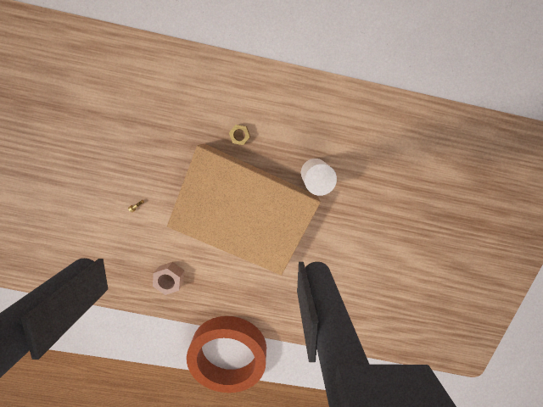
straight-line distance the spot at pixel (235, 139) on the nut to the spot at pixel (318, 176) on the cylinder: 0.097 meters
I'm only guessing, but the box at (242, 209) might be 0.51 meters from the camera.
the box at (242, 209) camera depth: 0.286 meters
